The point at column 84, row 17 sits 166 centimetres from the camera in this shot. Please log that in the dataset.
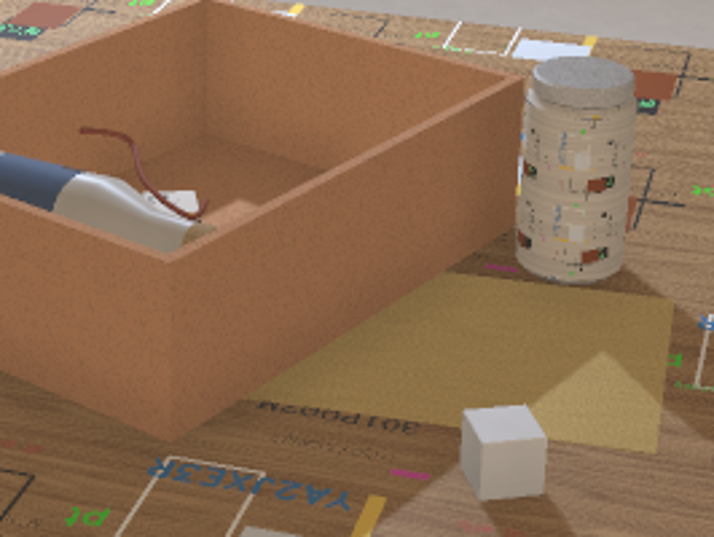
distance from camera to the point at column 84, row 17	166 centimetres
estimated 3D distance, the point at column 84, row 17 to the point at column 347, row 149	40 centimetres
